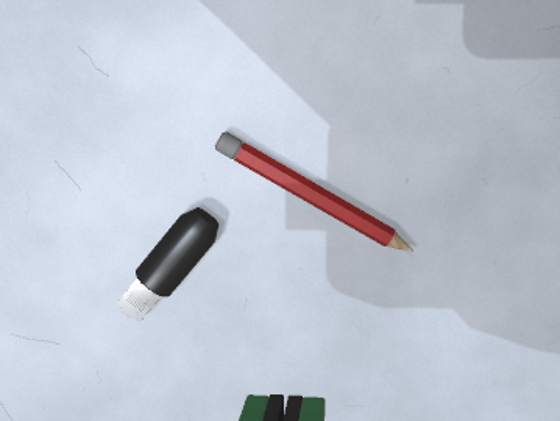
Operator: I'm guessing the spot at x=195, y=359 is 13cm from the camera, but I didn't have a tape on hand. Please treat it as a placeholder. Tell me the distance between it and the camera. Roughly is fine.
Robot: About 27cm.
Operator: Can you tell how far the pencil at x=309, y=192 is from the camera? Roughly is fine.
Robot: About 24cm.
